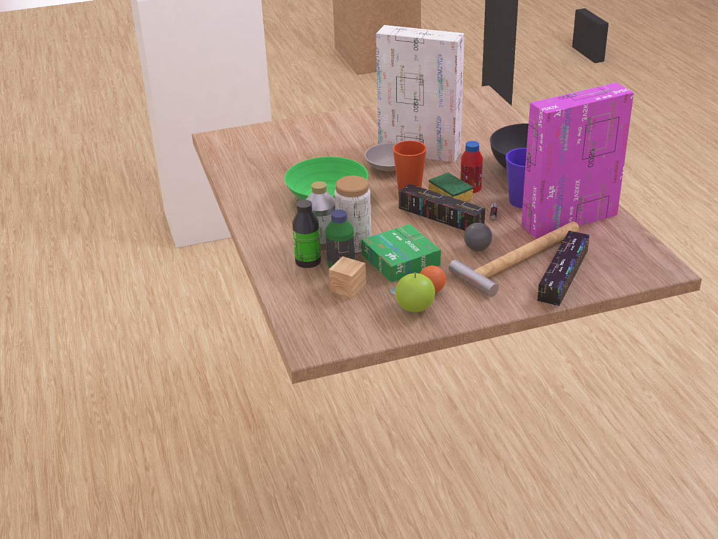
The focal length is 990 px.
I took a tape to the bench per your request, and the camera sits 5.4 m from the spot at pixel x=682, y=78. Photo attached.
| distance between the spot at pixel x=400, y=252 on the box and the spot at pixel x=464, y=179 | 0.4 m |
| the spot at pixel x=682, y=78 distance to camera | 5.4 m |
